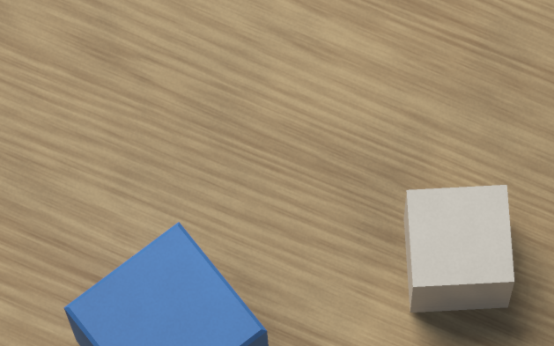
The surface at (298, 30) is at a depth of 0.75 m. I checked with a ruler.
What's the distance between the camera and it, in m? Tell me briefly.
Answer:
The answer is 0.75 m.
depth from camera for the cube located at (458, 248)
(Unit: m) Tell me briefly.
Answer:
The depth is 0.702 m.
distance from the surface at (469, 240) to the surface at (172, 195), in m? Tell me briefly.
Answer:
I get 0.087 m.
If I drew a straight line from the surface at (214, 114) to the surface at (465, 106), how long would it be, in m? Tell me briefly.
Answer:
0.07 m
